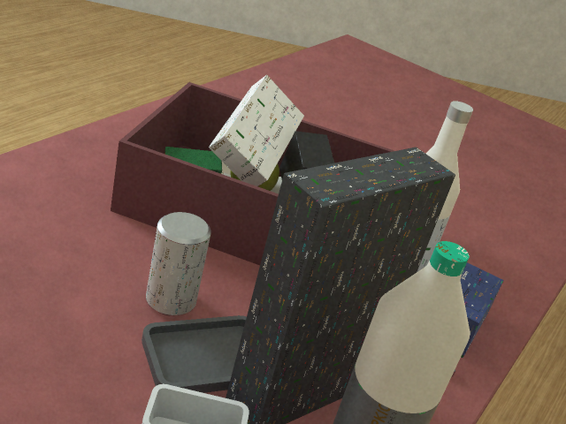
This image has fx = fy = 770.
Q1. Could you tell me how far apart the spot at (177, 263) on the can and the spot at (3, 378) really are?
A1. Just about 23.3 cm.

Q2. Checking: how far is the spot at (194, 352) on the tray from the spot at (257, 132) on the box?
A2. Just about 35.3 cm.

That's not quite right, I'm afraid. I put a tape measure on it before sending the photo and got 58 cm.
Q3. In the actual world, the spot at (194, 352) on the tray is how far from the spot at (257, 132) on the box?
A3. From what you told me, 58 cm.

